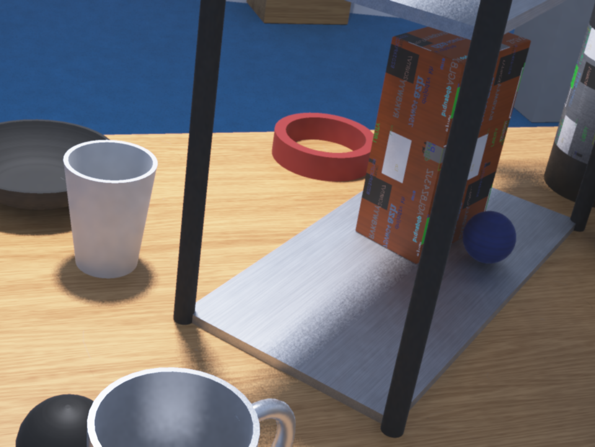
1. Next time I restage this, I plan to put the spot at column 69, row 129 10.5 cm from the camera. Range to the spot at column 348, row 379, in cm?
62.1
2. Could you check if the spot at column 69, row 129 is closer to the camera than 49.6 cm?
No.
